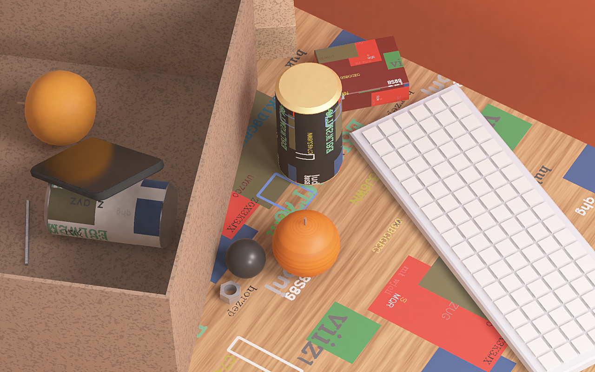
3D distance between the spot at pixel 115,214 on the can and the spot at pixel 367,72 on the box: 1.1 ft
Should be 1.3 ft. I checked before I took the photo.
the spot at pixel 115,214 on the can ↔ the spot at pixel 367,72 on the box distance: 1.3 ft
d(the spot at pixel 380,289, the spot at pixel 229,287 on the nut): 0.6 ft
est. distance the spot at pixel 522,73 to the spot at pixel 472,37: 0.3 ft
